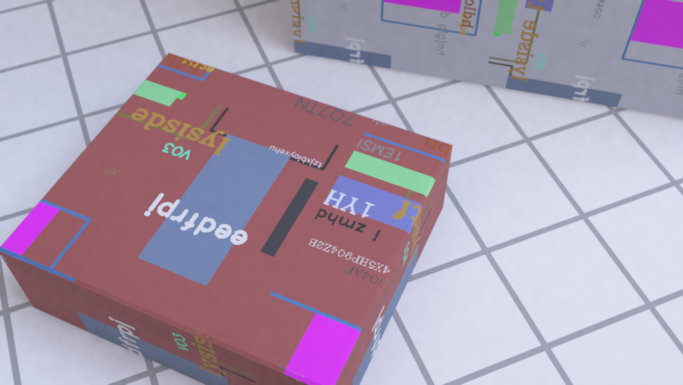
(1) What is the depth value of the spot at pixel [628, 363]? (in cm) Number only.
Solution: 19
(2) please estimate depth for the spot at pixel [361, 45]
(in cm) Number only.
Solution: 25
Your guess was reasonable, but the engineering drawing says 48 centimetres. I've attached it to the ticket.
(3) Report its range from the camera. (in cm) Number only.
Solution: 48
